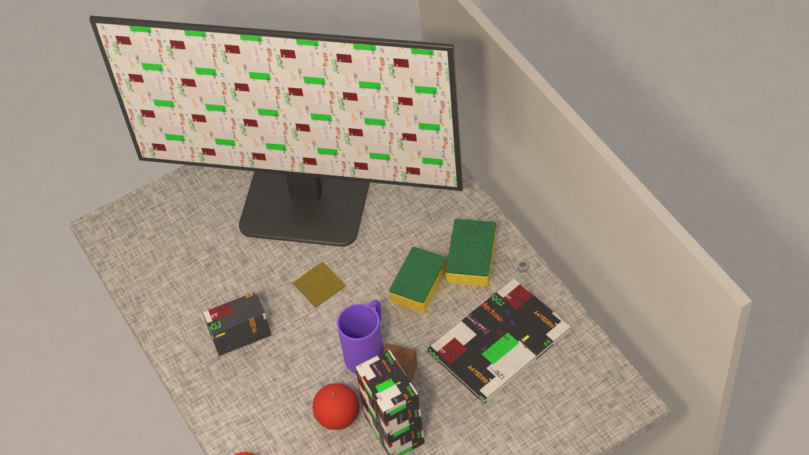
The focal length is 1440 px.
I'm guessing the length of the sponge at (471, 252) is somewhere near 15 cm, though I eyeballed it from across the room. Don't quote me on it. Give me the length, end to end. 12 cm or so.
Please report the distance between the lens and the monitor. I'd estimate 244 cm.
